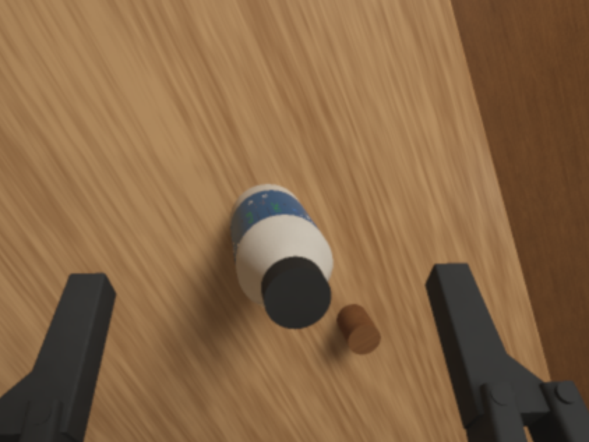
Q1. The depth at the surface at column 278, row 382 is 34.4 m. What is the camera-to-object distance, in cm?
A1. I think there's been a mix-up: it looks like 34.4 cm, not 34.4 m.

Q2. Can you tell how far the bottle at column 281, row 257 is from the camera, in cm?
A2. 20.7 cm.

